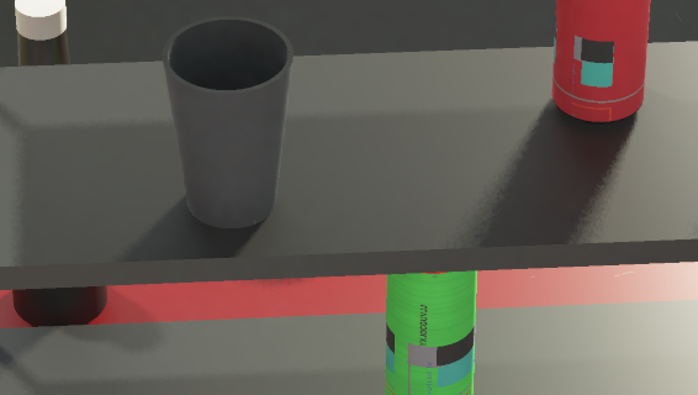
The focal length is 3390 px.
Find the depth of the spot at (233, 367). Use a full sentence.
In camera coordinates, the spot at (233, 367) has a depth of 208 cm.
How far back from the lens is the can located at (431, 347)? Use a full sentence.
The distance between the lens and the can located at (431, 347) is 199 cm.
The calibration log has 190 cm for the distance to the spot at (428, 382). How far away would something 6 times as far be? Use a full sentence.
Going by the figure you gave, it's 1140 cm.
